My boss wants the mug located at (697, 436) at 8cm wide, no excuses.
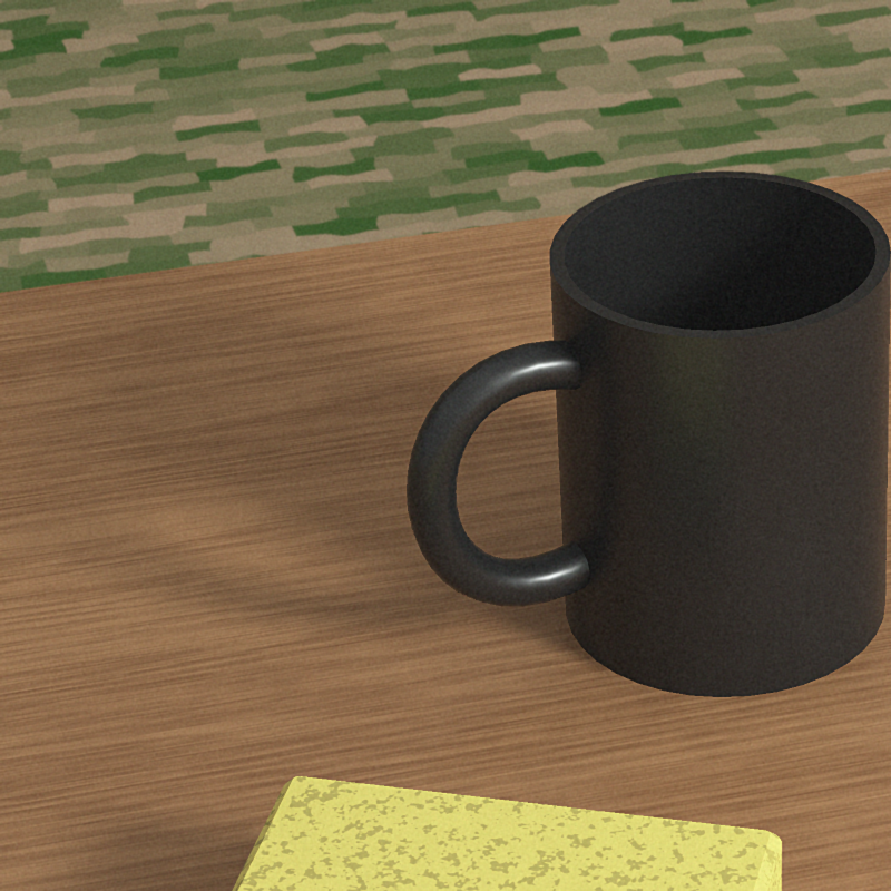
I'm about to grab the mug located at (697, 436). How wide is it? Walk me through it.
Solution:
Distance: about 69.0 cm
Edges: (420, 429), (886, 436)
Span in pixels = sqrt((886 - 420)^2 + (436 - 429)^2) = 466 px
Focal length: about 3420 px
Actual span = distance * span in pixels / focal length = 69.0 * 466 / 3420 = 9.4 cm
